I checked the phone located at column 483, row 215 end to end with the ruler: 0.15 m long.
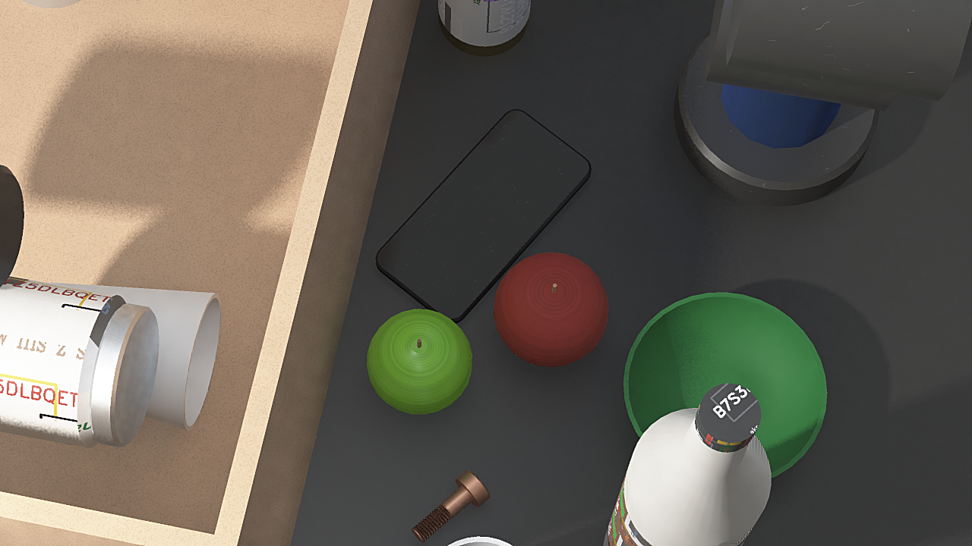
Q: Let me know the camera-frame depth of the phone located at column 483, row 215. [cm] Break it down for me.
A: True span = 15.0 cm, as given
Edges: (411, 296), (554, 135)
Span in the image = sqrt((554 - 411)**2 + (296 - 135)**2) = 215 px
Focal length ~ 2000 px
Depth = focal length * true span / span in the image = 2000 * 15.0 / 215 = 139.5 cm
